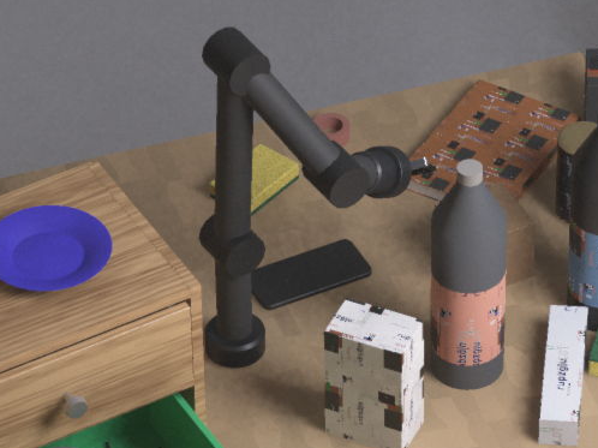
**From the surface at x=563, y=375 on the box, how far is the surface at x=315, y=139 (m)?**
0.44 m

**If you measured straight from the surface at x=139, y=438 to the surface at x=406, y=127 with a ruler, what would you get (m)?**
0.67 m

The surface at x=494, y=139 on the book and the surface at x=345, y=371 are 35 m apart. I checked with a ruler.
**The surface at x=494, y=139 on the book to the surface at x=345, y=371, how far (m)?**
Roughly 0.56 m. The 35 m figure must have the wrong number or unit.

